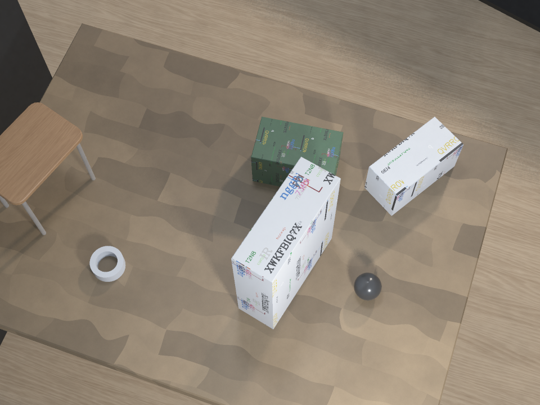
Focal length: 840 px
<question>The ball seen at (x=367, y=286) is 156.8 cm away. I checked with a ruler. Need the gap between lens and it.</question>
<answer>156.8 cm</answer>
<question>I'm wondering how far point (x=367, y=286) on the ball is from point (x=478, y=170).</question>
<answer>36.6 cm</answer>
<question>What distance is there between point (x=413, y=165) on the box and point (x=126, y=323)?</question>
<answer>62.8 cm</answer>
